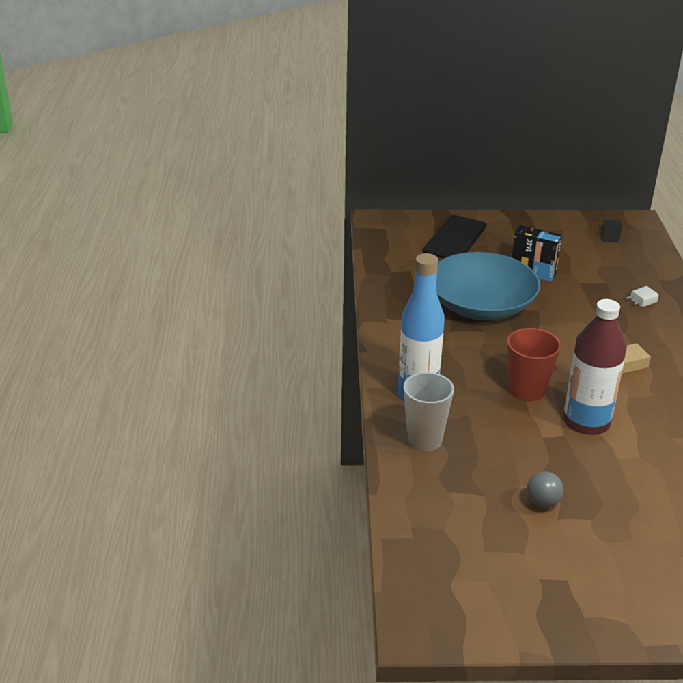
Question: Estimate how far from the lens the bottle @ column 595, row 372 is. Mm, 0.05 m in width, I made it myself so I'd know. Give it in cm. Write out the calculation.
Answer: True size ≈ 5.0 cm (your figure)
Opposite edges: (572, 362), (622, 371)
Size in the image = sqrt((622 - 572)^2 + (371 - 362)^2) = 51 px
Focal length ≈ 1060 px
Distance from the camera = focal length * true size / size in the image = 1060 * 5.0 / 51 = 103.9 cm
